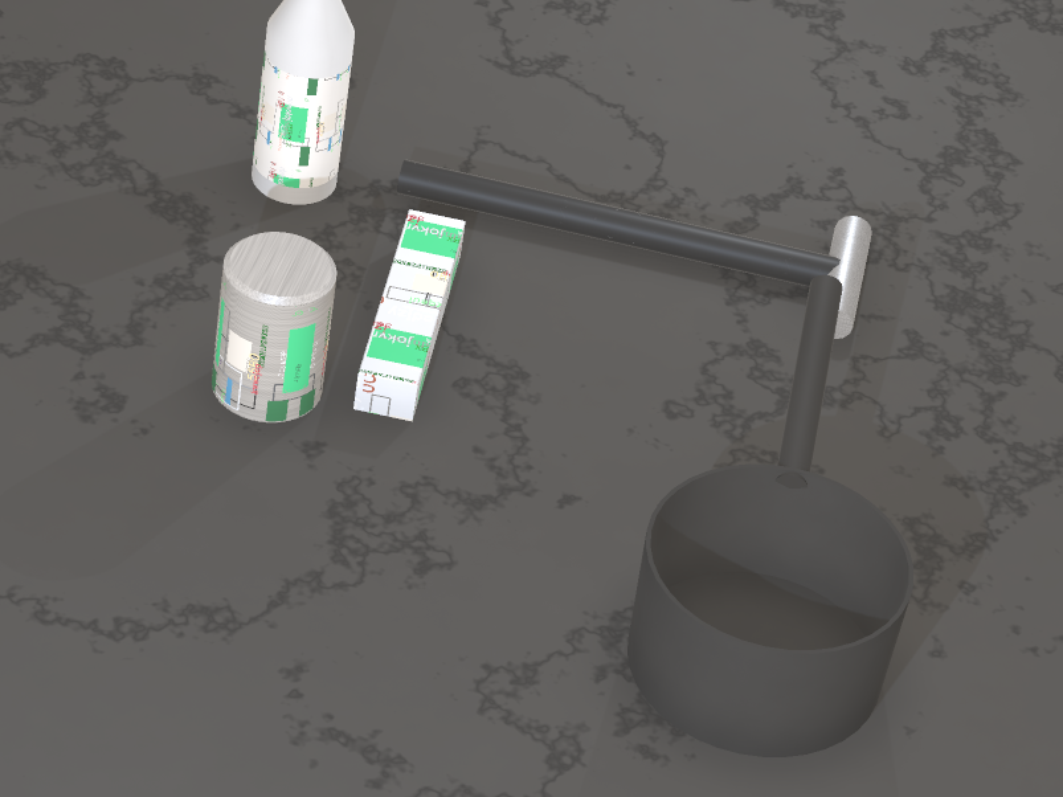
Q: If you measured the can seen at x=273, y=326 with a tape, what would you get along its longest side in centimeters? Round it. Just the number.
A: 13
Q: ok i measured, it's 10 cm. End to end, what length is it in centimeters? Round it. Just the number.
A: 10
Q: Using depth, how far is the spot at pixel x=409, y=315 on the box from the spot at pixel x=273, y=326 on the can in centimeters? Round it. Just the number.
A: 11
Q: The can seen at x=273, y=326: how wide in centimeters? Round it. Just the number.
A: 6
